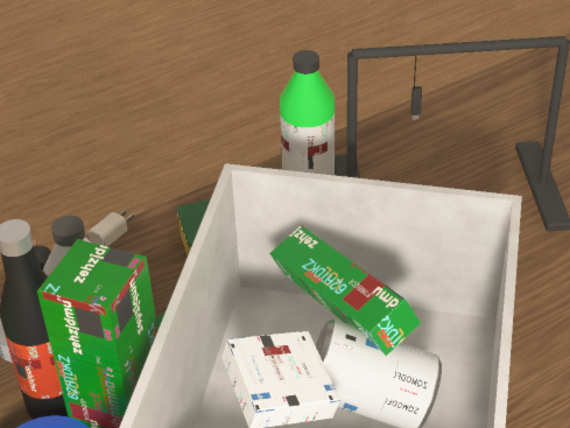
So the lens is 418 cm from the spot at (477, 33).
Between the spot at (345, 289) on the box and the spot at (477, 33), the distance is 295 cm.
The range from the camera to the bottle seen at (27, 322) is 140 cm.
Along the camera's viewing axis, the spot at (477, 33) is 418 cm out.
